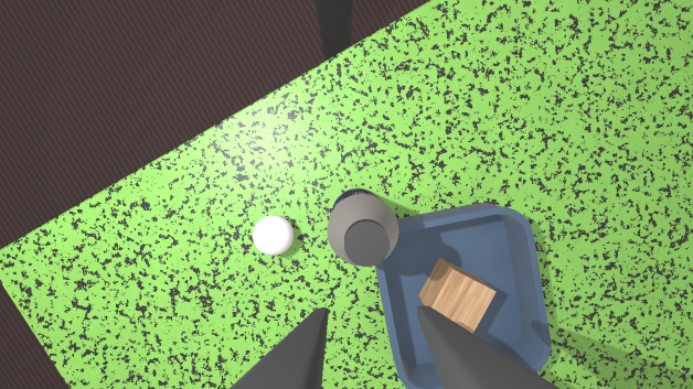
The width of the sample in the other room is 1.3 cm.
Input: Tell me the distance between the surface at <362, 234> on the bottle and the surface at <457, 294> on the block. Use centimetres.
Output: The distance is about 17.5 cm.
